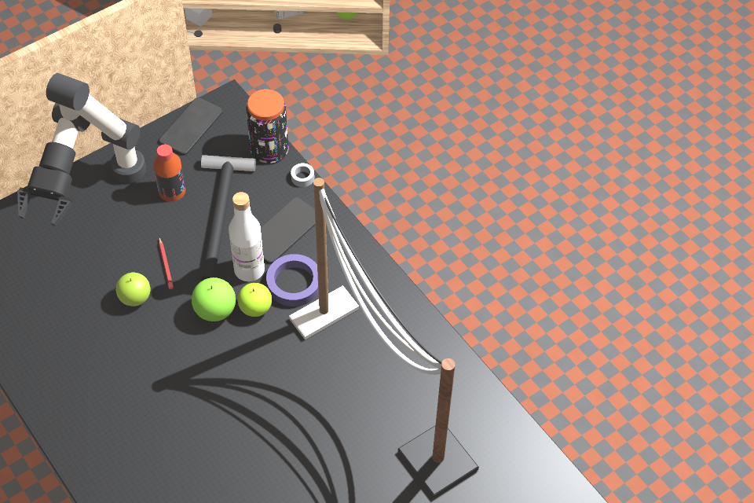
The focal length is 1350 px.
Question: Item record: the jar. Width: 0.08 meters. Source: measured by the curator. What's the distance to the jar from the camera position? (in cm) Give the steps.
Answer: Real size ≈ 8.0 cm, as given
Edge pixels: (248, 128), (286, 124)
Size in pixels = sqrt((286 - 248)^2 + (128 - 124)^2) = 38 px
Distance from the camera = focal length * real size / size in pixels = 1350 * 8.0 / 38 = 284.2 cm
